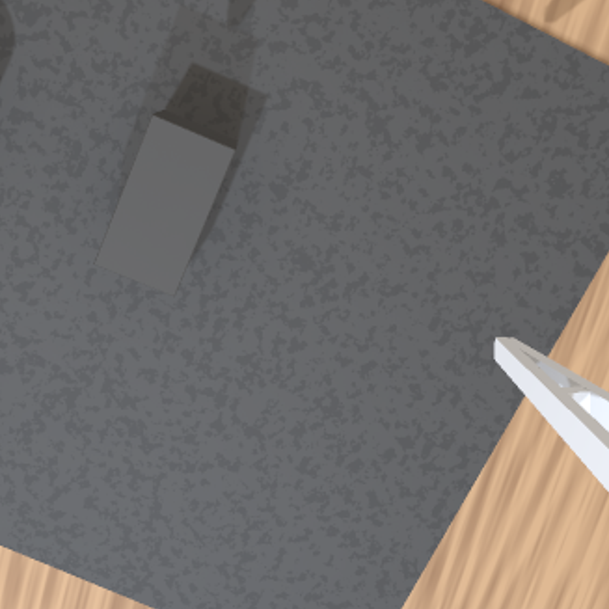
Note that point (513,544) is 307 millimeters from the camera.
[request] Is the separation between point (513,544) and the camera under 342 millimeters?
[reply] yep
